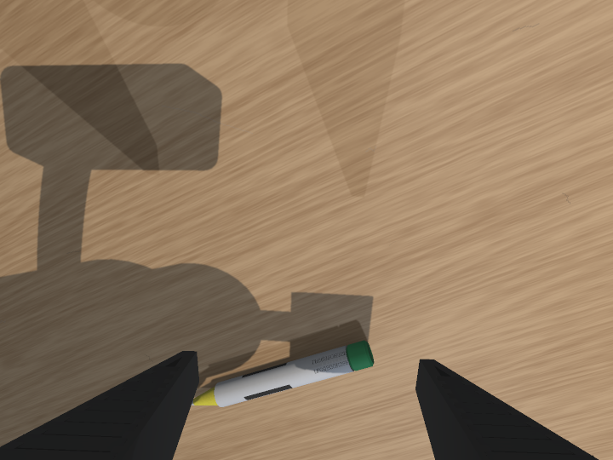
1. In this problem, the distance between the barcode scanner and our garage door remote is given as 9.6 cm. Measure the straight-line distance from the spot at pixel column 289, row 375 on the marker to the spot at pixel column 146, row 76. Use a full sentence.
The spot at pixel column 289, row 375 on the marker and the spot at pixel column 146, row 76 are 14.4 cm apart.
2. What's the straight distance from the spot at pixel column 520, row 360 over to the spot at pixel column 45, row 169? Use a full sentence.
Measured in 3D, the distance from the spot at pixel column 520, row 360 to the spot at pixel column 45, row 169 is 23.4 cm.
